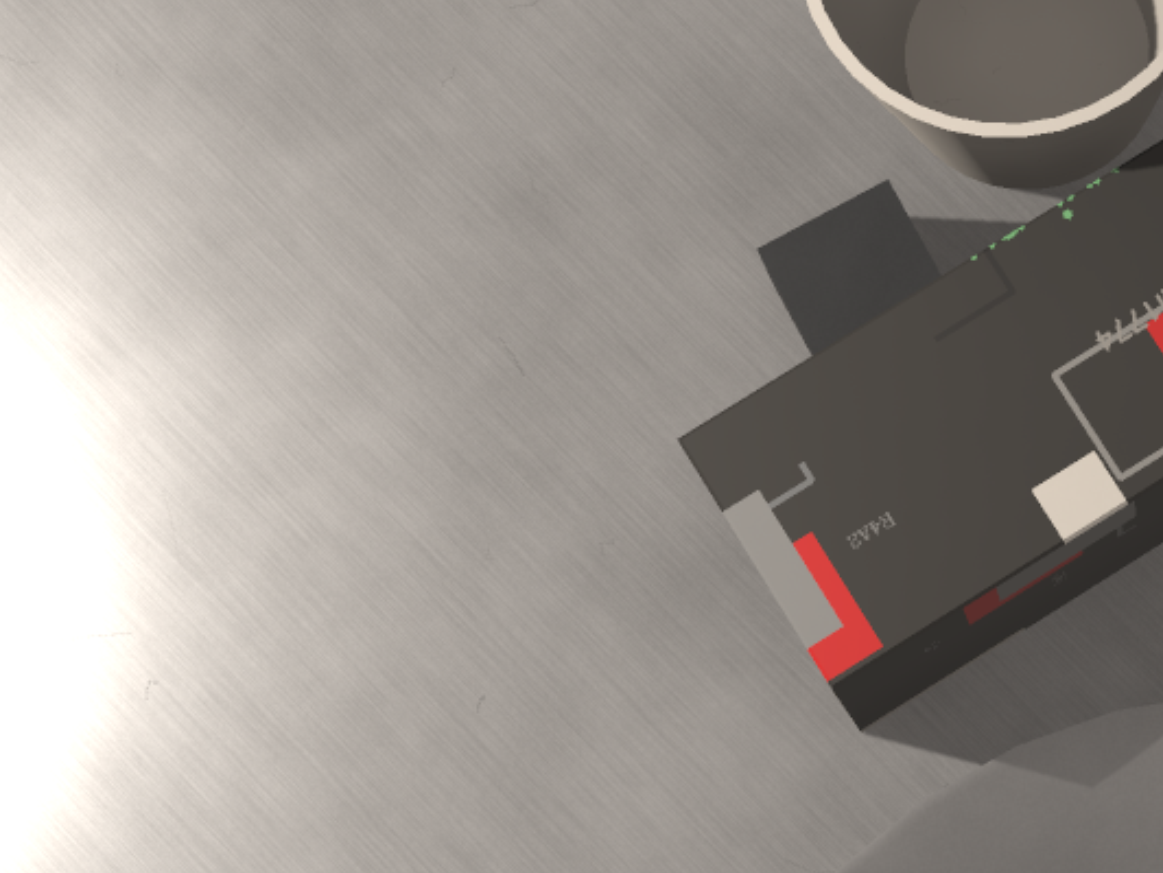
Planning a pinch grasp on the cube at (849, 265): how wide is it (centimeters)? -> Roughly 3.3 centimetres.
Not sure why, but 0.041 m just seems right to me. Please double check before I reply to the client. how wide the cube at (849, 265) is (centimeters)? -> The cube at (849, 265): about 3.3 centimetres.
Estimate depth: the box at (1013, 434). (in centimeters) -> 85 centimetres or so.
